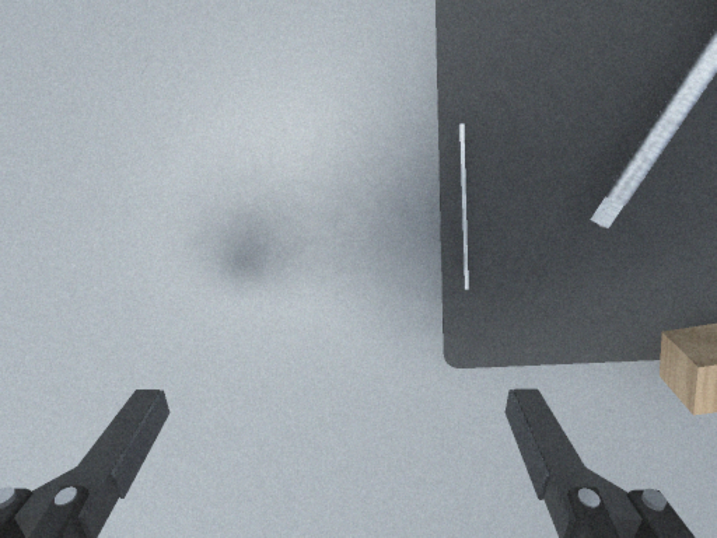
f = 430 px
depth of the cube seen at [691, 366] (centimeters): 18
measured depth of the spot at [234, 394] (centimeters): 23
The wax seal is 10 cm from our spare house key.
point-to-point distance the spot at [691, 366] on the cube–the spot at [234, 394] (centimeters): 21
